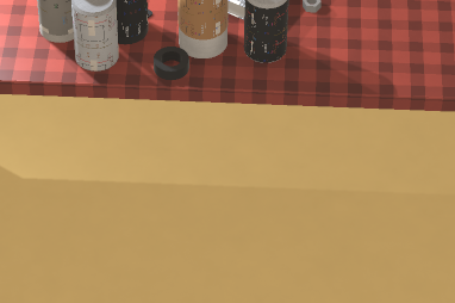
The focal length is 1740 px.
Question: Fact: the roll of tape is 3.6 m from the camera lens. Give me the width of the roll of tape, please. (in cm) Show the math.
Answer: Depth = 360.0 cm (as stated)
Endpoints: (154, 63), (188, 63)
Span in the image = 188 - 154 = 34 px
True span = depth * span in the image / focal length = 360.0 * 34 / 1740 = 7.0 cm
